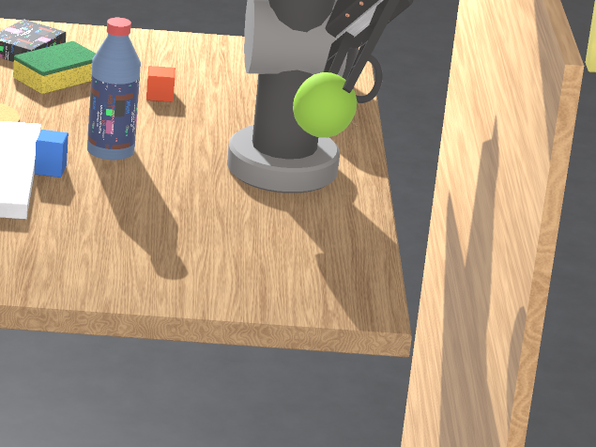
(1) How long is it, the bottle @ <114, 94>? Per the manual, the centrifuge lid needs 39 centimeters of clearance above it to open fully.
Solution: Roughly 18 centimeters.
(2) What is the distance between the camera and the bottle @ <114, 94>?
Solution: Somewhere near 285 centimeters.
